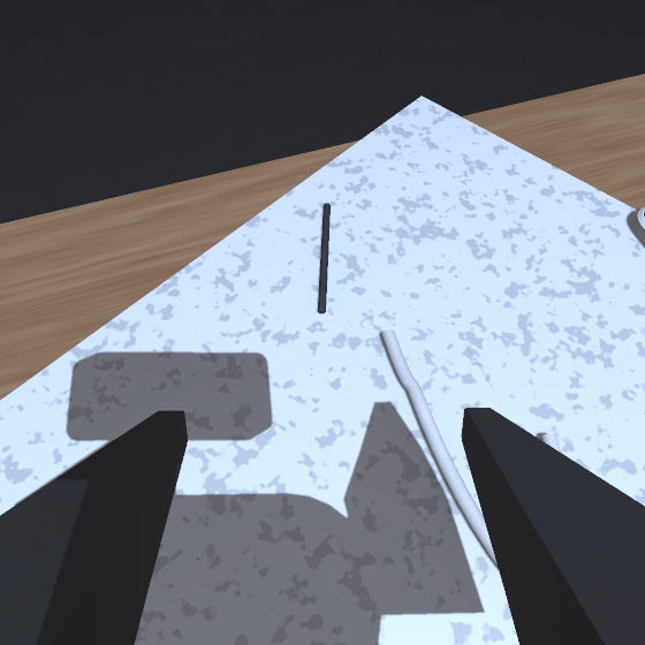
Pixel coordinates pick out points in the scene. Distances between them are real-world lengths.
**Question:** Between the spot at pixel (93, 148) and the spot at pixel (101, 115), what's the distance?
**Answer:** I'd say 12.6 centimeters.

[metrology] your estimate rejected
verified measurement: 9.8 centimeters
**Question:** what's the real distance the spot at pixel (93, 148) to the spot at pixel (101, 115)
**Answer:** Straight line: 9.8 centimeters.

